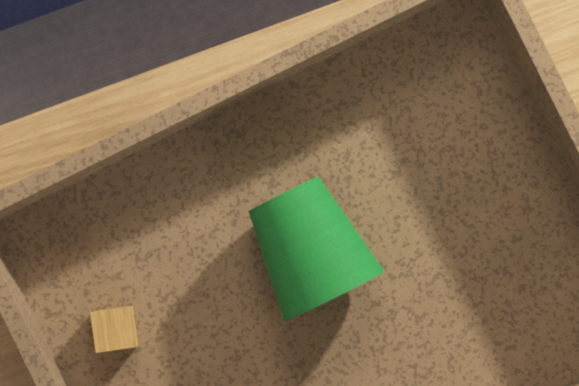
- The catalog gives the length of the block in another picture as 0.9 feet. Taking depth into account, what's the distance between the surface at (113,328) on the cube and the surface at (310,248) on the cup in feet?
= 0.5
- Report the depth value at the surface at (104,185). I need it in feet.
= 4.7
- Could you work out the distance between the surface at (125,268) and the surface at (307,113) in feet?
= 0.5
